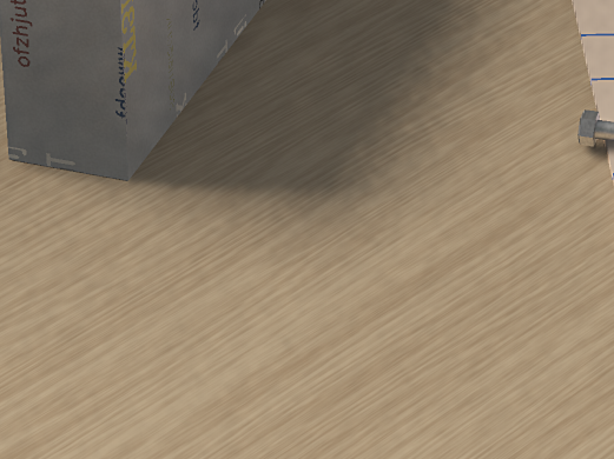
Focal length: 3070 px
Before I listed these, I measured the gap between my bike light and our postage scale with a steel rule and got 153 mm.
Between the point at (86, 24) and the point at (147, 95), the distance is 38 mm.
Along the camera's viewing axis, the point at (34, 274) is 877 mm out.
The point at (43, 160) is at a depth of 925 mm.
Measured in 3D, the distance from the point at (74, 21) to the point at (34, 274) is 76 mm.
